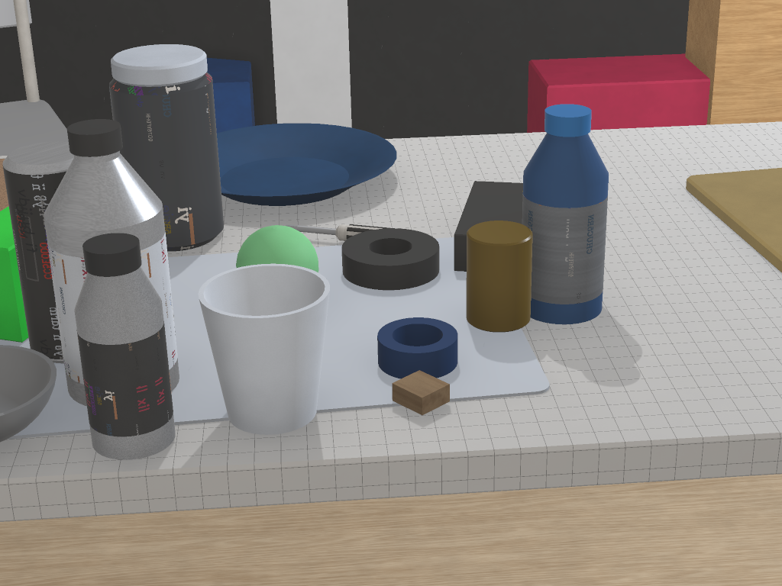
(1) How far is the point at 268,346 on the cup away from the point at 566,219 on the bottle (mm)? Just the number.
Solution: 235
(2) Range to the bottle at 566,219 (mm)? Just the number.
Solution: 852
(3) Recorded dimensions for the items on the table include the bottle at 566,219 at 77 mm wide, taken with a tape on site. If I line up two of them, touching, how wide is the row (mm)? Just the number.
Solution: 154
